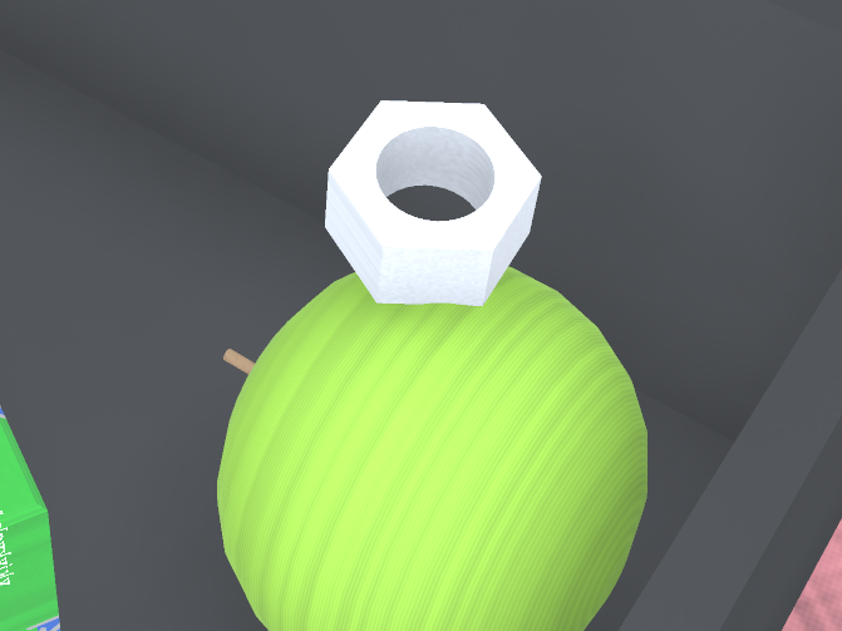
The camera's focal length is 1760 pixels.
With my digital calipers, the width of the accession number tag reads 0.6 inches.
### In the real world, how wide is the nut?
1.4 inches

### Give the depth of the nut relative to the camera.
12.5 inches

